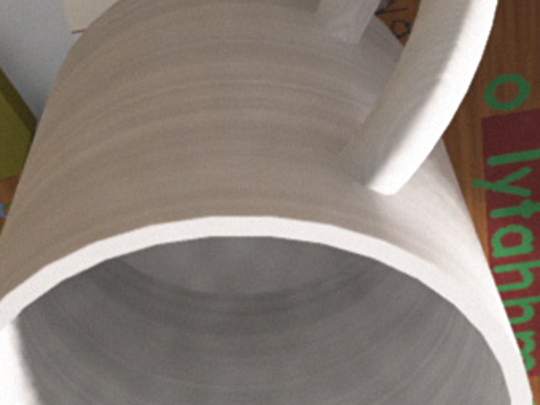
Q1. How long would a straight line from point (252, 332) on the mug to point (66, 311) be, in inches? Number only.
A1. 1.9

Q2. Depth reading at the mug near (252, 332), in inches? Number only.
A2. 8.8

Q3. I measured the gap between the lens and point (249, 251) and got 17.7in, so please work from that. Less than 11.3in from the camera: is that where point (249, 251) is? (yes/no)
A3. No.

